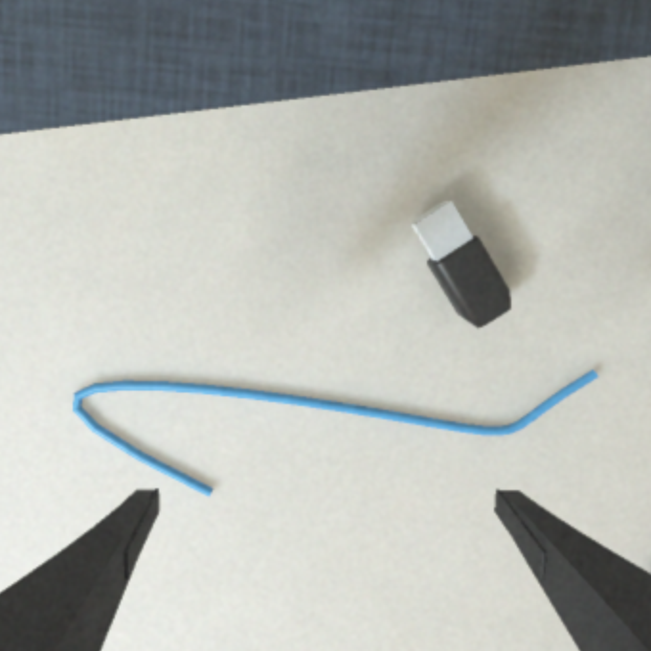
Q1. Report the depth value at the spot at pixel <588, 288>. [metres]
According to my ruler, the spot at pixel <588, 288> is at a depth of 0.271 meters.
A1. 0.271 meters

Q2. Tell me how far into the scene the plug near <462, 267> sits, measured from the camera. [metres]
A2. ~0.247 meters

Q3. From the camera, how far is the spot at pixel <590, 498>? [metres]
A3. ~0.291 meters

